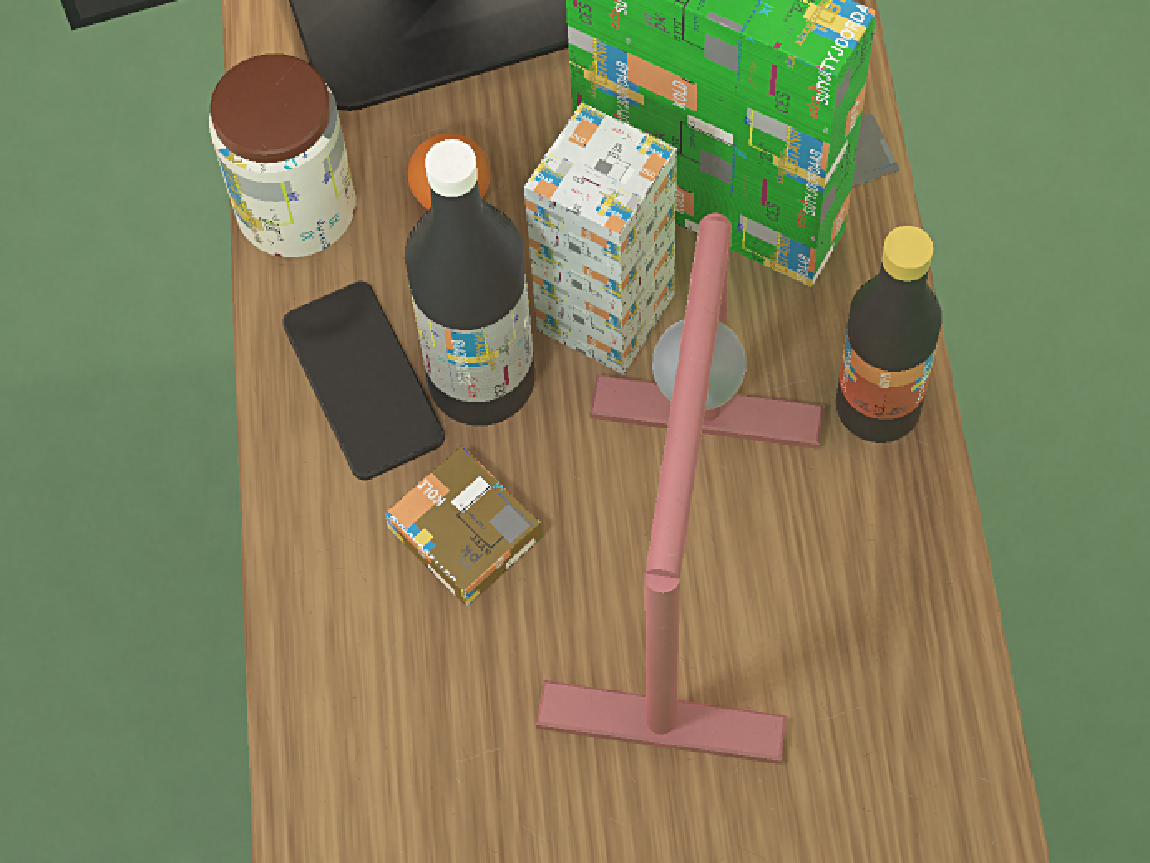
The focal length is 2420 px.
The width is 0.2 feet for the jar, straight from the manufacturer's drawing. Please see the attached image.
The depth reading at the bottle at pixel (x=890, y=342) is 3.7 feet.
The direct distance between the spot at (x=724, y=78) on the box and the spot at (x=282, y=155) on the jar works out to 0.7 feet.
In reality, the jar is 0.2 feet wide.
